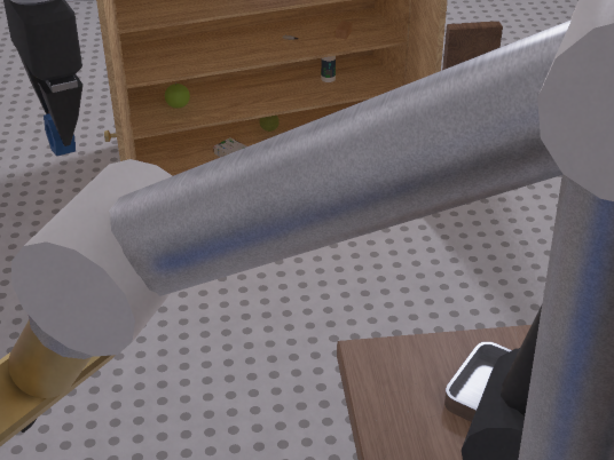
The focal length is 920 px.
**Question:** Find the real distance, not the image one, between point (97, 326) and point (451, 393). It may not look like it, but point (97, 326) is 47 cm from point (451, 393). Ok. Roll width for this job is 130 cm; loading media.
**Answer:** 47 cm.

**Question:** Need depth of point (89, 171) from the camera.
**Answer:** 205.6 cm.

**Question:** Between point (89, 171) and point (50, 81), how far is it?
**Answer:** 154.8 cm.

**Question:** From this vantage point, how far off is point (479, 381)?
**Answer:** 77.6 cm.

